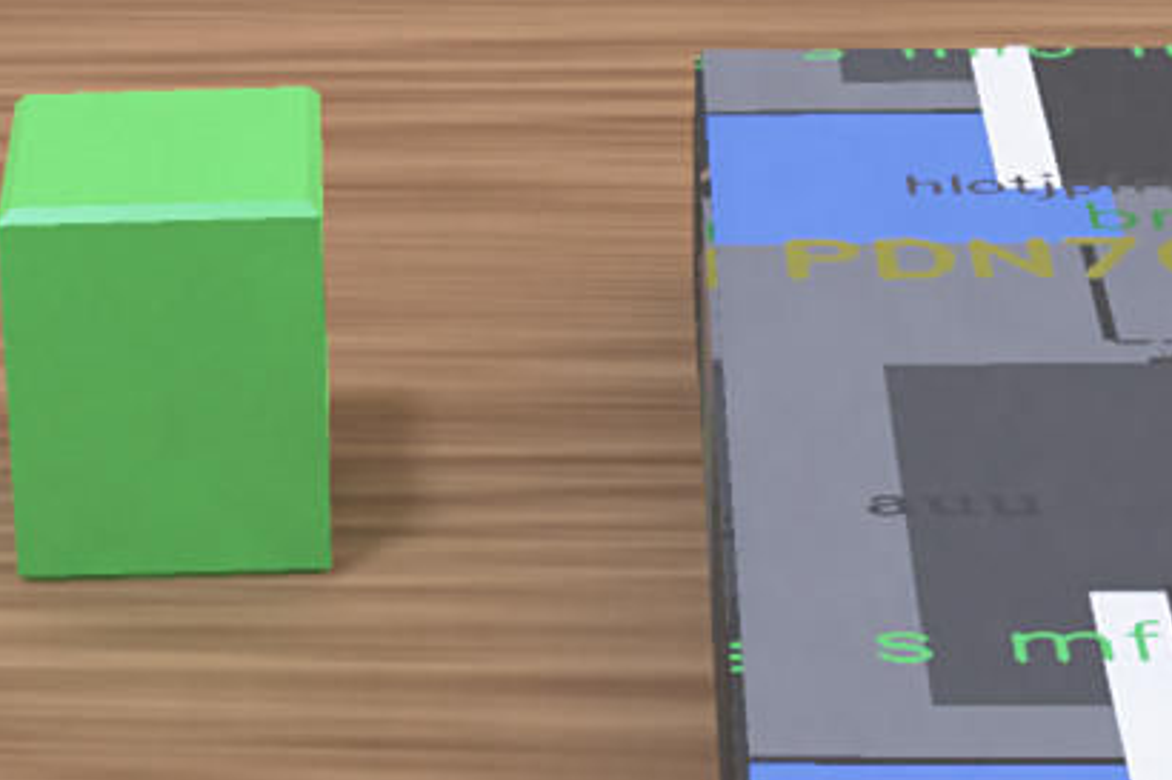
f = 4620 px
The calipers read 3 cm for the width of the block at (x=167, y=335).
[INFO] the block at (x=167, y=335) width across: 3 cm.
